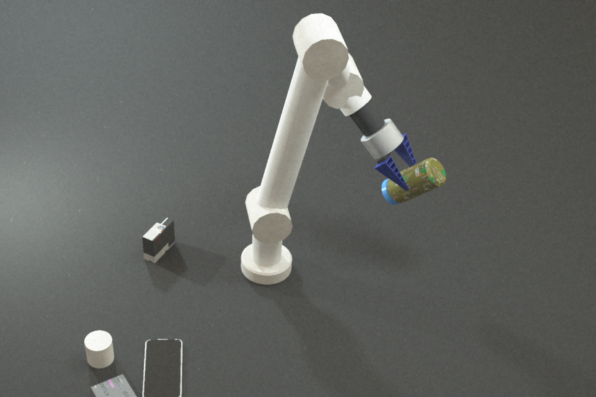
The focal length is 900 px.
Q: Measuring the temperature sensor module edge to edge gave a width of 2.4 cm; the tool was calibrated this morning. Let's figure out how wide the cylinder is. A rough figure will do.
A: 5 cm
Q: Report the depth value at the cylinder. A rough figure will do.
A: 175 cm
